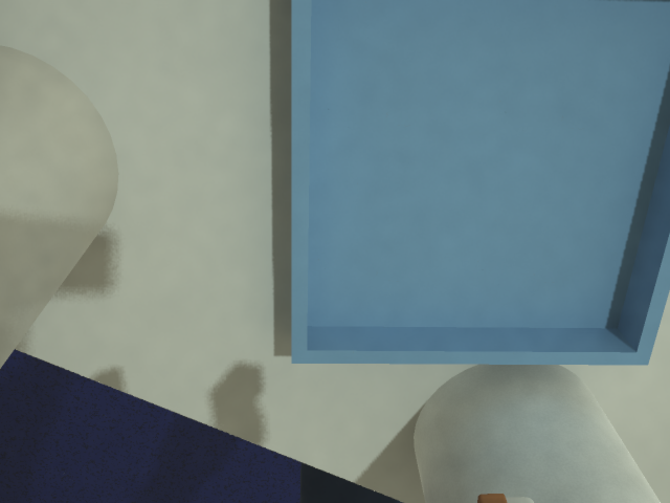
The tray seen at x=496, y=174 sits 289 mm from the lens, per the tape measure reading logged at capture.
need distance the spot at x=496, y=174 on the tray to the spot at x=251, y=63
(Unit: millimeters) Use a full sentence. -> A string stretched from the spot at x=496, y=174 on the tray to the spot at x=251, y=63 would measure 117 mm.
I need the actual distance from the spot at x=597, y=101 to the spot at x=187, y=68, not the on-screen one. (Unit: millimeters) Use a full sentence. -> The distance from the spot at x=597, y=101 to the spot at x=187, y=68 is 173 mm.
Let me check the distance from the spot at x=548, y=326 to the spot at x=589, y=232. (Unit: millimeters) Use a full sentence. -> As the crow flies, the spot at x=548, y=326 to the spot at x=589, y=232 is 53 mm.
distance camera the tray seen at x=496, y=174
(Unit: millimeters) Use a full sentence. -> The distance between the lens and the tray seen at x=496, y=174 is 289 mm.
